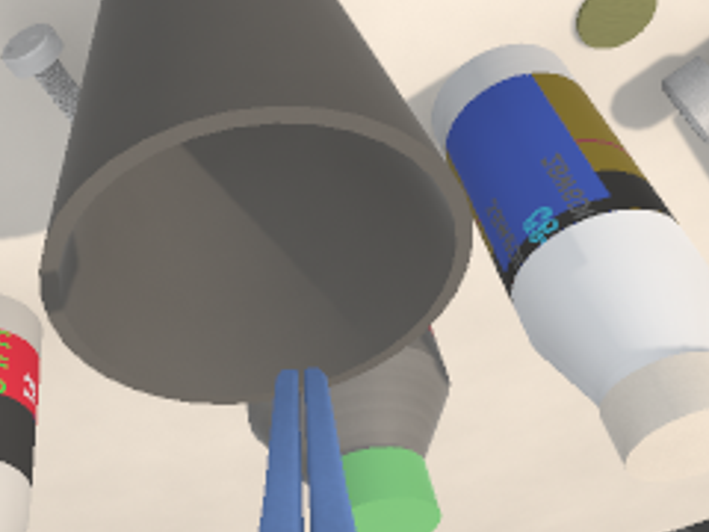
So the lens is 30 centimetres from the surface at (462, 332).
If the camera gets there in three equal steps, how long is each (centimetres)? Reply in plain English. That comes to 10 centimetres.
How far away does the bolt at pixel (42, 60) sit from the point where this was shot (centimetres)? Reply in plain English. Depth: 16.9 centimetres.
